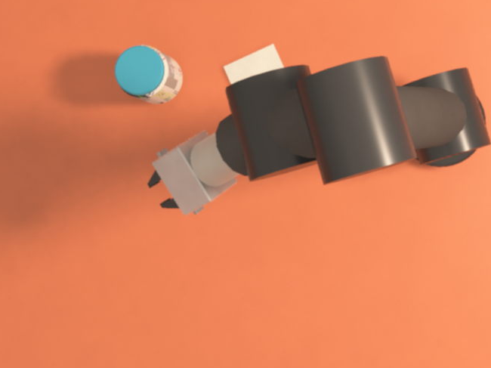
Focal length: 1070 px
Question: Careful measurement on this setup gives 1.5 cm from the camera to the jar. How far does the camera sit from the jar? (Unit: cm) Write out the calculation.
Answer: 1.5 cm can't be right, so I'll go by the picture.
Real span ≈ 7.3 cm
Edges: (136, 97), (159, 51)
Span in the image = √((159 - 136)² + (97 - 51)²) = 51 px
Depth = focal length · real span / span in the image = 1070 · 7.3 / 51 = 153.2 cm
